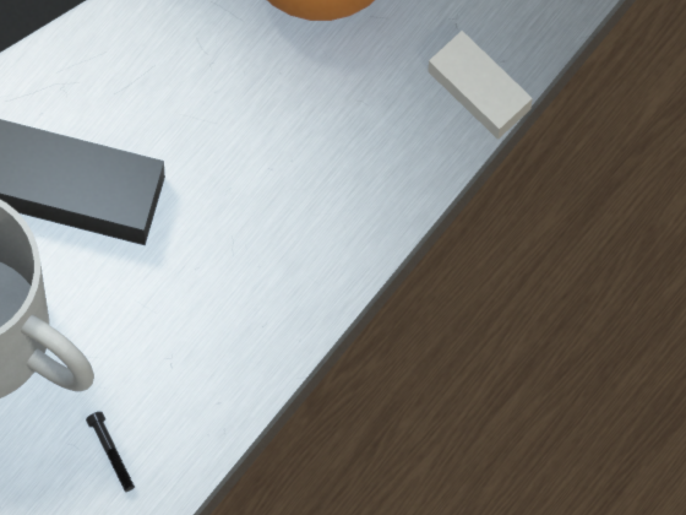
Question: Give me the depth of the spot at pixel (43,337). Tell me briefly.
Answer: 2.33 m or so.

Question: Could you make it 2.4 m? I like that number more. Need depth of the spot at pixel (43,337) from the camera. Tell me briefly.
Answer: I'd estimate 2.33 m.

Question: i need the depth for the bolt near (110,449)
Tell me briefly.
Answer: 2.4 m from the camera.

